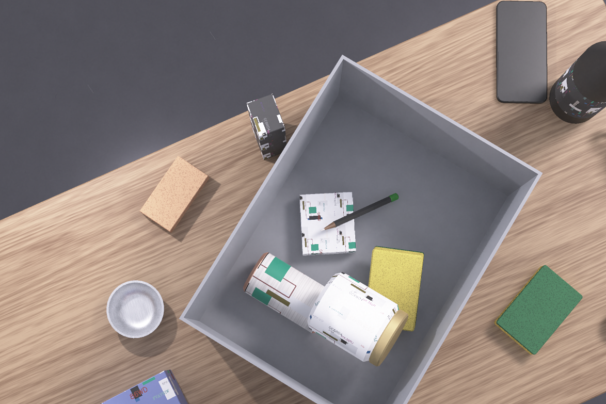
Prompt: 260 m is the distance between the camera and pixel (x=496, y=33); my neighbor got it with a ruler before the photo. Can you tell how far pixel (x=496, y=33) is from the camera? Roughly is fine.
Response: I think there's been a mix-up: it looks like 1.7 m, not 260 m.

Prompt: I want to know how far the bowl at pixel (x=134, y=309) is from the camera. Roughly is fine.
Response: 1.7 m.

